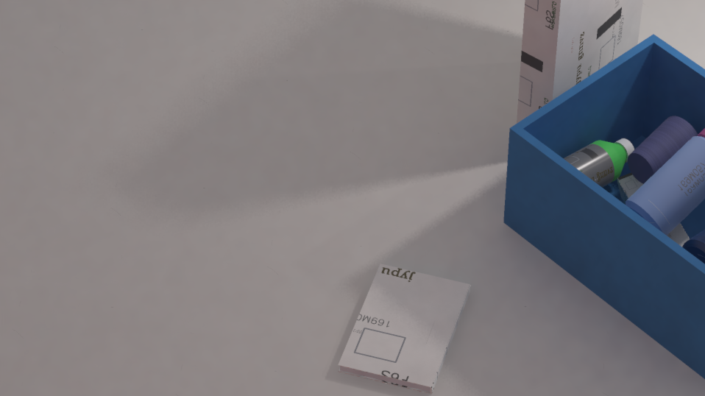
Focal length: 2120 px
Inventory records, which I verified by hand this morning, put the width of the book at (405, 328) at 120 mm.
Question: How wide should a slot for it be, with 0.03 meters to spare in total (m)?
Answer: 0.15 meters

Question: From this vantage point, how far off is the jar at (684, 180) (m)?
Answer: 2.6 meters

